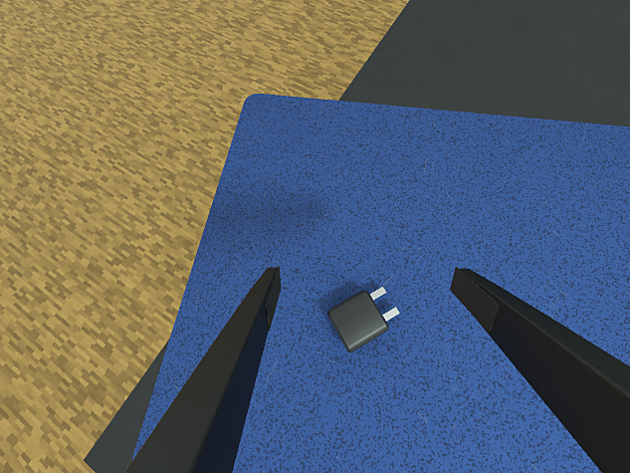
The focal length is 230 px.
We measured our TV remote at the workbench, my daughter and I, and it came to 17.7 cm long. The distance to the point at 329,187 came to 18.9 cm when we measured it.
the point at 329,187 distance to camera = 18.9 cm
